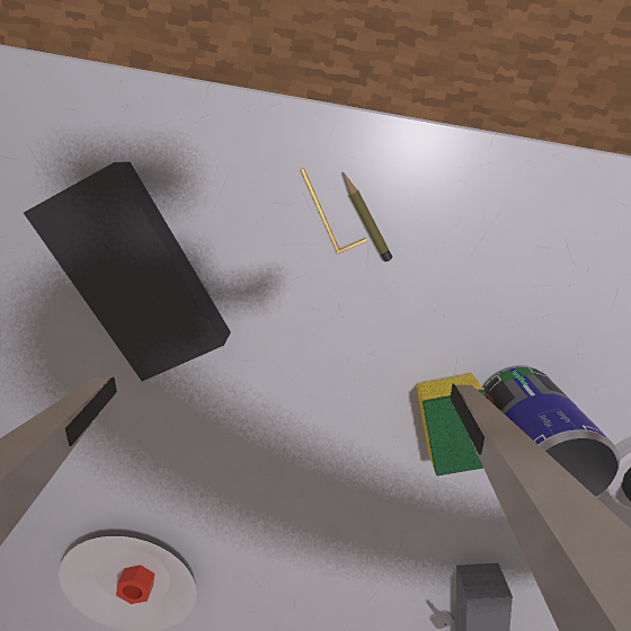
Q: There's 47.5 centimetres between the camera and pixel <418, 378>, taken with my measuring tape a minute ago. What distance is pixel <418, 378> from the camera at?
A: 47.5 centimetres
